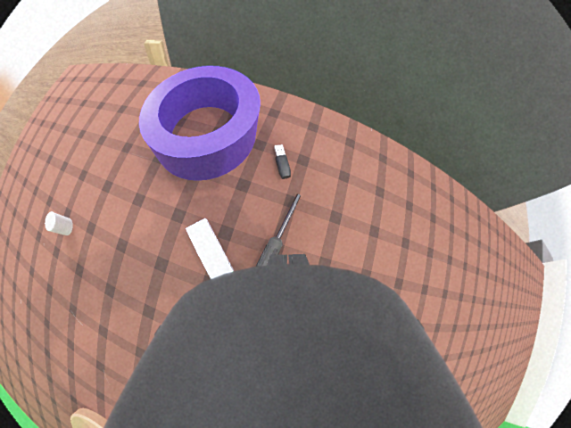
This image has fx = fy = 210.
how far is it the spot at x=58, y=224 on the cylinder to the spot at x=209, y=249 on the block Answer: about 17.6 cm
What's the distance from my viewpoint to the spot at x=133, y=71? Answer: about 20.8 cm
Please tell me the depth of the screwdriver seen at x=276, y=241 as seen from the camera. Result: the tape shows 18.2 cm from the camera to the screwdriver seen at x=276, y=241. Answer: 18.2 cm
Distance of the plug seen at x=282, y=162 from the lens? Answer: about 20.4 cm
